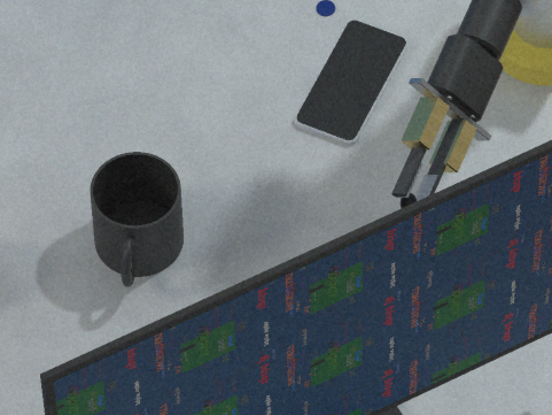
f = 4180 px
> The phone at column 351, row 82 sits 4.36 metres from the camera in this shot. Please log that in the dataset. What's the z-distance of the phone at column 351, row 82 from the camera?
4.36 metres
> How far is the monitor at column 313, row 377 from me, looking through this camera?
3.92 metres
